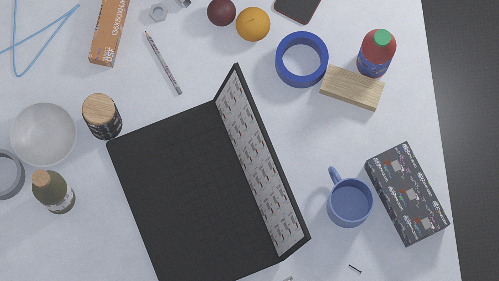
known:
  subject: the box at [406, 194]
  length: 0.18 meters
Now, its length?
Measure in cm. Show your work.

Actual span ≈ 18.0 cm (as stated)
No estimate is needed, so the answer is 18.0 cm.
